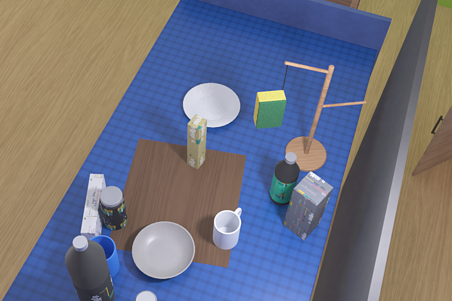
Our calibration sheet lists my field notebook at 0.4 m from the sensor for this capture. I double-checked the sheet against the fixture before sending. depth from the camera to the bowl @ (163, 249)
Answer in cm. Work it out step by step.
Real size ~ 16.4 cm
Edges: (132, 249), (194, 249)
Apparent size = 194 - 132 = 62 px
Focal length ~ 590 px
Depth = focal length * real size / apparent size = 590 * 16.4 / 62 = 156.1 cm
